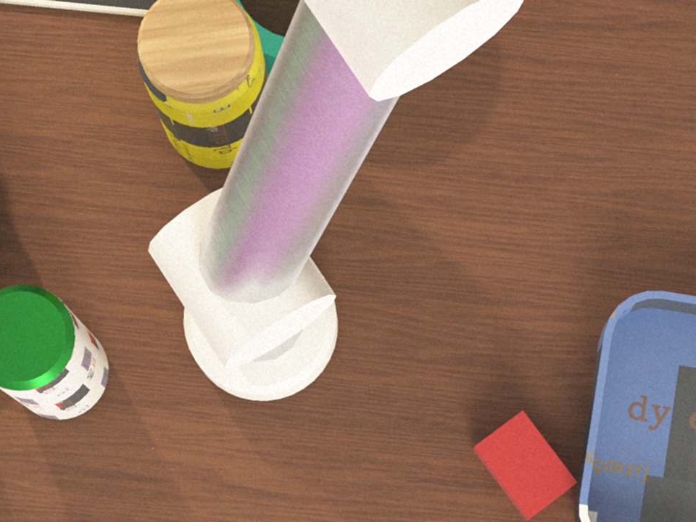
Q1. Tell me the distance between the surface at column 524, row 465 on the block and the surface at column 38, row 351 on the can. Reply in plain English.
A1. roughly 0.273 m

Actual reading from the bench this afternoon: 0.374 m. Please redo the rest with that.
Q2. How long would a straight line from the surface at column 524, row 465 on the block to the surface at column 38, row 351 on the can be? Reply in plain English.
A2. It's 0.374 m, as stated.

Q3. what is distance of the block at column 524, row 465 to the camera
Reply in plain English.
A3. 1.594 m from the camera.

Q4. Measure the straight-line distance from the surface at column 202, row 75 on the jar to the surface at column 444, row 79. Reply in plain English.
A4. Straight line: 0.272 m.

